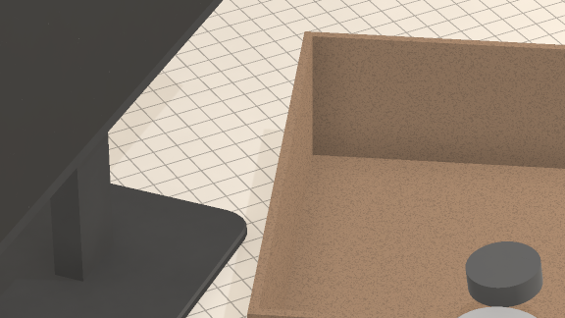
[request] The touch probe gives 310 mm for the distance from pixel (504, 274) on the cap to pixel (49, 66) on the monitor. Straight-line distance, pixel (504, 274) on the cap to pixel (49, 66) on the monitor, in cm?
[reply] 31 cm
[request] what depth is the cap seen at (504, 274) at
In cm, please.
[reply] 175 cm
